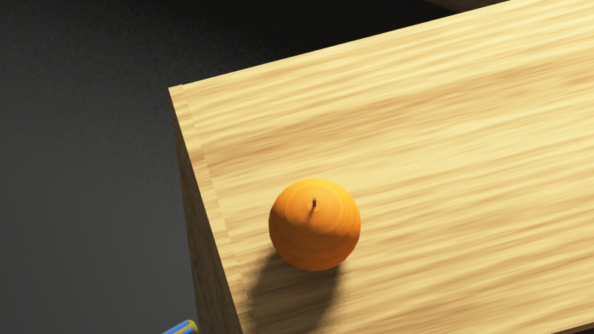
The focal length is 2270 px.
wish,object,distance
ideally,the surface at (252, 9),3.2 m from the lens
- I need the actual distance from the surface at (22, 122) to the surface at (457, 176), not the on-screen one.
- about 0.8 m
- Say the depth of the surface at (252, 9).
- about 2.46 m
